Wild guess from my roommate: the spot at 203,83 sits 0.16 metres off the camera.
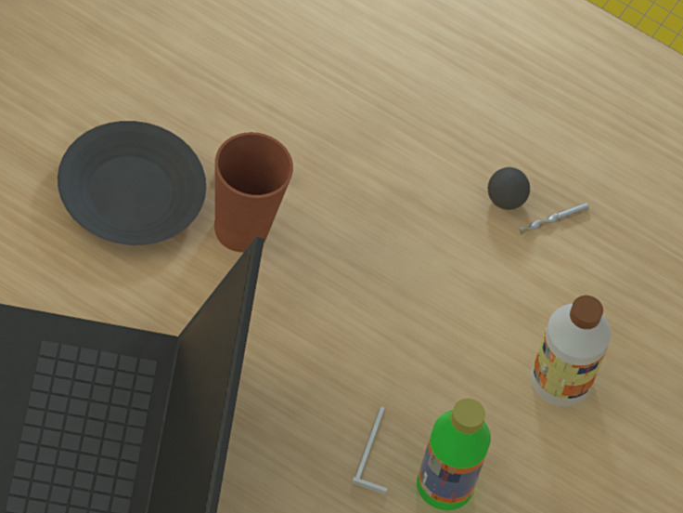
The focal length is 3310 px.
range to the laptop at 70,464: 3.08 metres
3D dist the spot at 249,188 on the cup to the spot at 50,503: 0.39 metres
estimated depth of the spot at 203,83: 3.35 metres
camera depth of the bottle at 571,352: 3.12 metres
